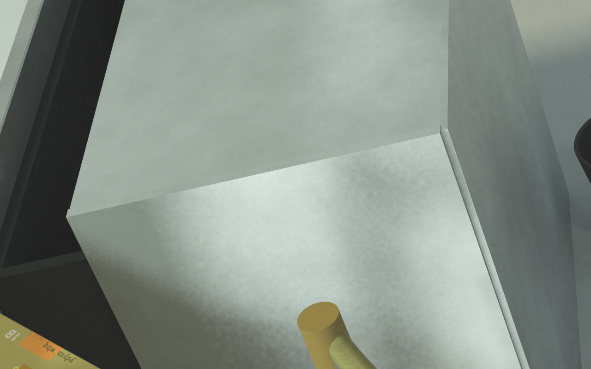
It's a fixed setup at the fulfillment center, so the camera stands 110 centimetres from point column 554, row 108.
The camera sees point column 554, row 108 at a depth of 110 centimetres.
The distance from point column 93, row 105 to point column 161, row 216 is 19.7 centimetres.
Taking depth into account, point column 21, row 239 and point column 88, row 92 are 13.5 centimetres apart.
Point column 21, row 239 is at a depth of 78.9 centimetres.
